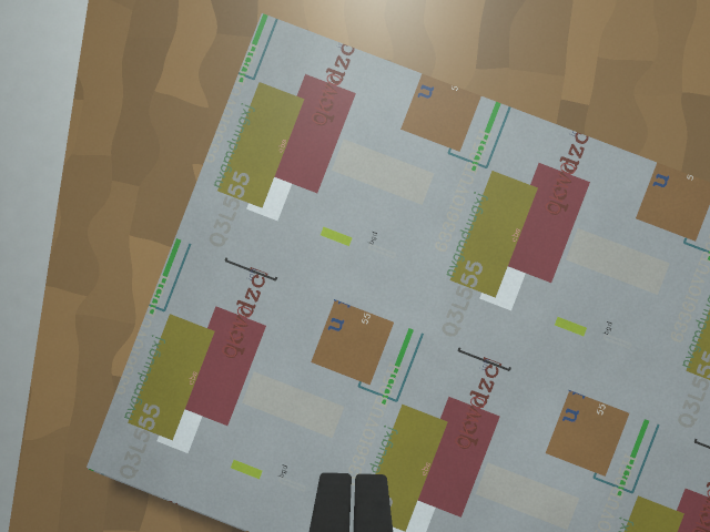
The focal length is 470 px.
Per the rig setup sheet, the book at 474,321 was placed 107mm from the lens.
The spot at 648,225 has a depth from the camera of 105mm.
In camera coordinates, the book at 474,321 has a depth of 107mm.
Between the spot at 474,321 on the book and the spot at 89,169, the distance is 104mm.
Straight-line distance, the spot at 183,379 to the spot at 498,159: 88mm.
